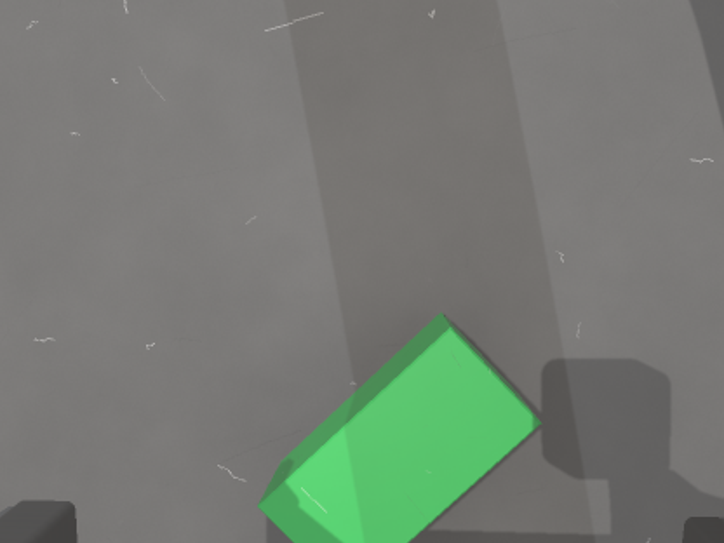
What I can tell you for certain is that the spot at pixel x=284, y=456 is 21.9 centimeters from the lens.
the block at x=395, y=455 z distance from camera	17.6 centimeters
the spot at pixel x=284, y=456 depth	21.9 centimeters
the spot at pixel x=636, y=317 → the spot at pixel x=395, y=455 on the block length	10.3 centimeters
